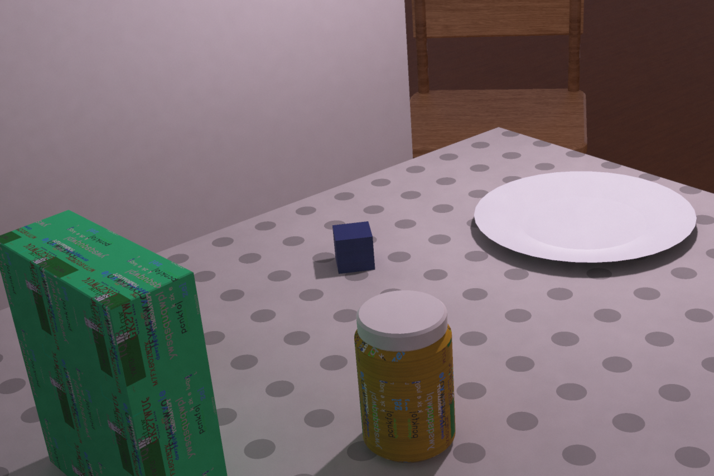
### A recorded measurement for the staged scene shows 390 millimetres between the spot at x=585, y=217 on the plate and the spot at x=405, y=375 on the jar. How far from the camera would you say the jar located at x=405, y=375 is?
Roughly 590 millimetres

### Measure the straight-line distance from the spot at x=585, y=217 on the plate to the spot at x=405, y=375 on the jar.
390 millimetres

